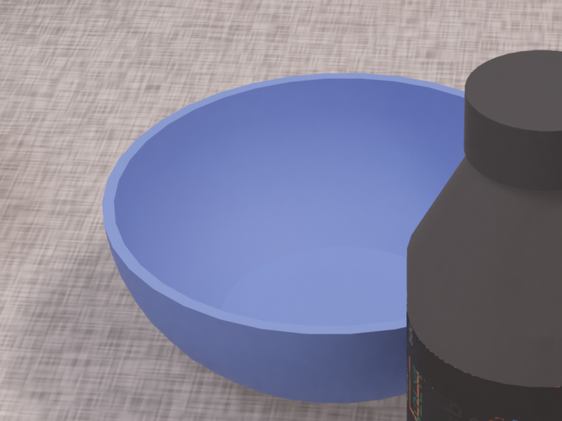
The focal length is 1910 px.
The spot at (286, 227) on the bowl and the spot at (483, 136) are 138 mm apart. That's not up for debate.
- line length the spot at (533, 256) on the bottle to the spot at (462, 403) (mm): 28
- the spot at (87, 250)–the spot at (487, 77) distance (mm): 157
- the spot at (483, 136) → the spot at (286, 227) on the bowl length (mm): 138
